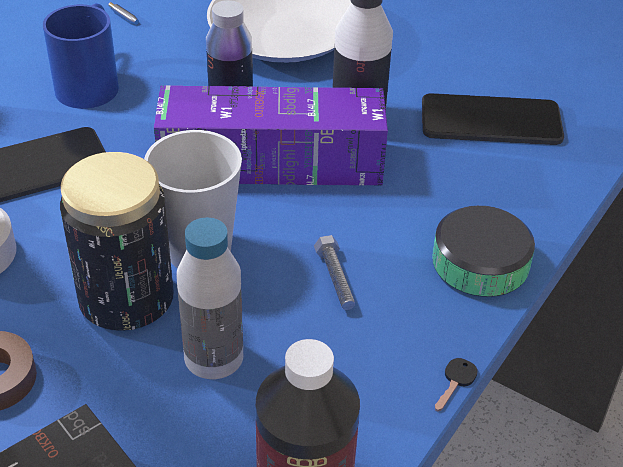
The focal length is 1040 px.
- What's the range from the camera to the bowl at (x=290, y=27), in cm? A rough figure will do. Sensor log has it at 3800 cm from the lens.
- It looks closer to 118 cm, so I'd double-check that 3800 cm.
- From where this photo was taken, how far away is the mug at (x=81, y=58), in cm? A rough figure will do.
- 102 cm
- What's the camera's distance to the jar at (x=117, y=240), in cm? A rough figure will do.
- 78 cm
